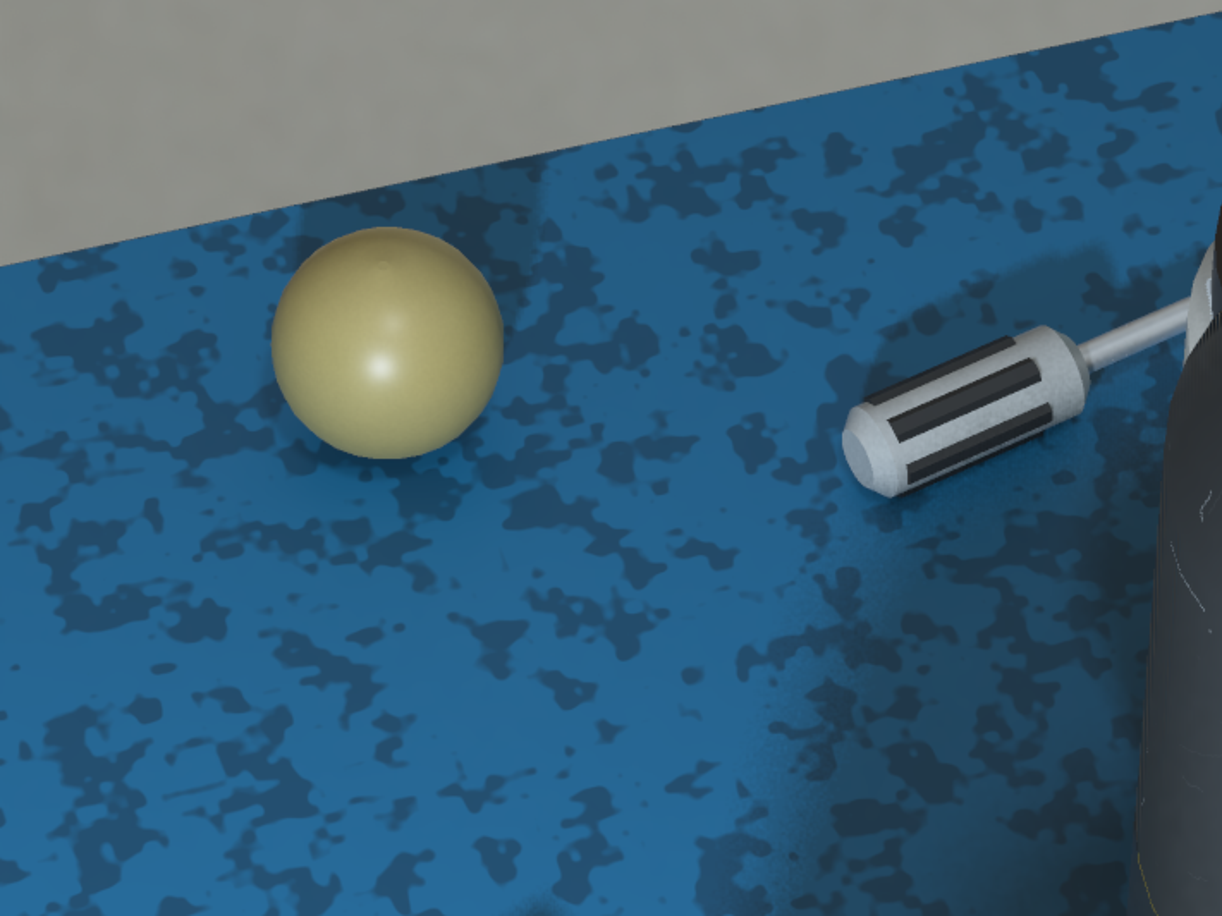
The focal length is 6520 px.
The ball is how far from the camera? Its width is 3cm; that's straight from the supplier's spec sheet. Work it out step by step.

Physical span = 3.0 cm (given)
Endpoints: (272, 342), (502, 342)
Span in pixels = 502 - 272 = 230 px
Distance = focal length · physical span / span in pixels = 6520 · 3.0 / 230 = 85.0 cm
